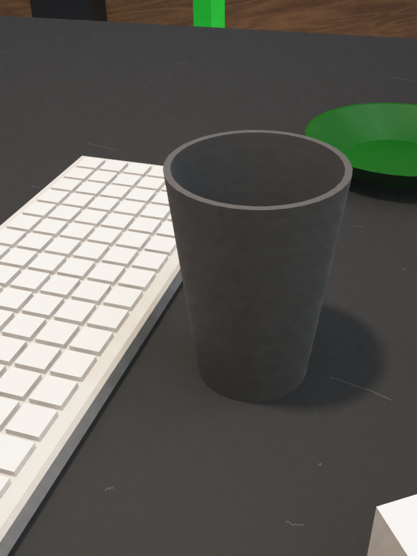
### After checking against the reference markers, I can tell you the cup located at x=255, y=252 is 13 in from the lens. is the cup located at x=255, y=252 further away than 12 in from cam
Yep

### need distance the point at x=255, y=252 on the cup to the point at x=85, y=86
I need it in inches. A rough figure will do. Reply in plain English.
25 in

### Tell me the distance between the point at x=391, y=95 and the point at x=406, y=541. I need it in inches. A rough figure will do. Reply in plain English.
28 in

